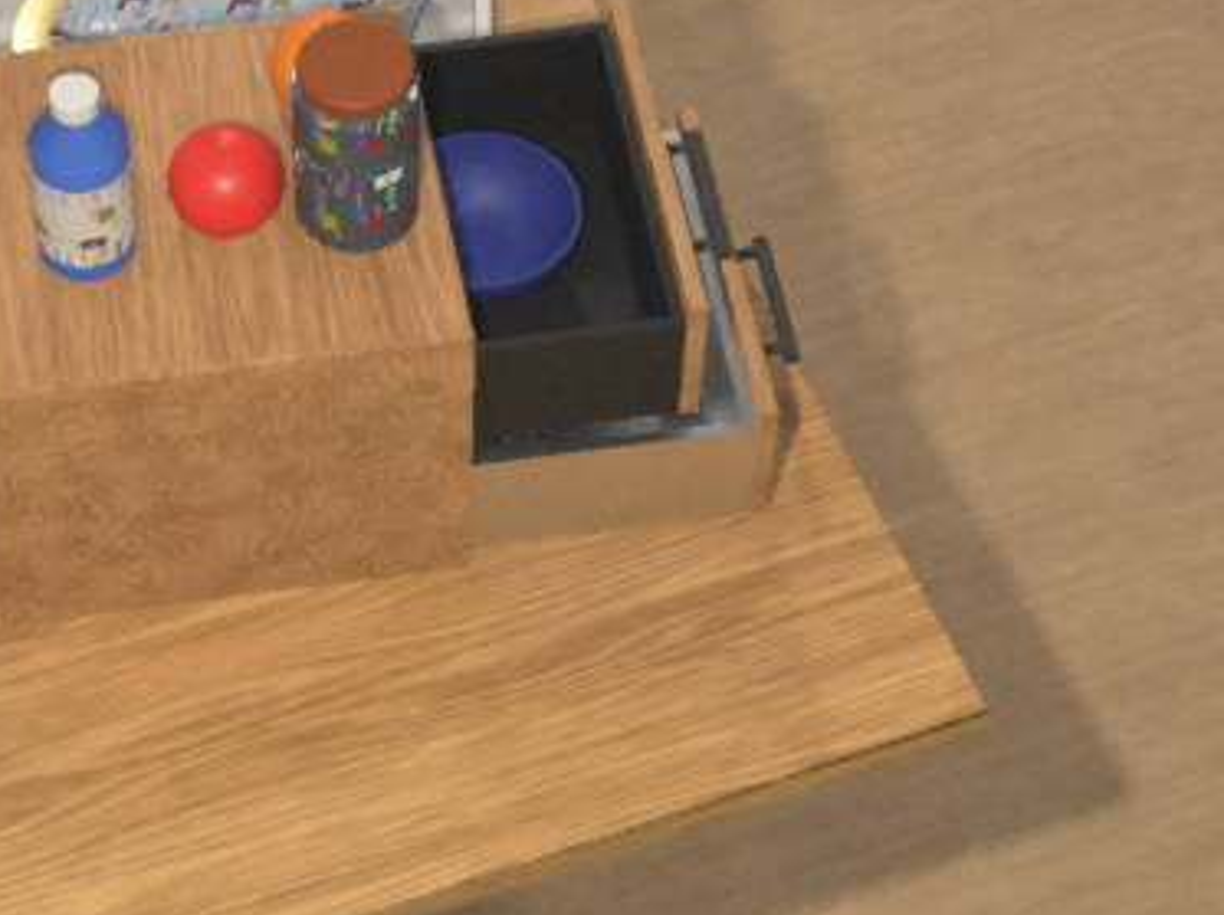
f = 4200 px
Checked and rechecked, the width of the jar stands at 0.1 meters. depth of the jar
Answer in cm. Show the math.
Physical span = 10.0 cm (your figure)
Opposite edges: (293, 136), (418, 136)
Span in pixels = 418 - 293 = 125 px
Distance from the camera = focal length * physical span / span in pixels = 4200 * 10.0 / 125 = 336.0 cm
